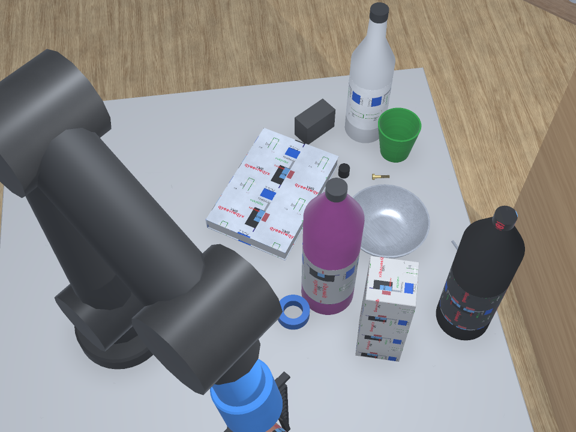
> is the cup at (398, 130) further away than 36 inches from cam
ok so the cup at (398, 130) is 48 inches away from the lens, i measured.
yep
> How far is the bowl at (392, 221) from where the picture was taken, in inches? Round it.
~45 inches
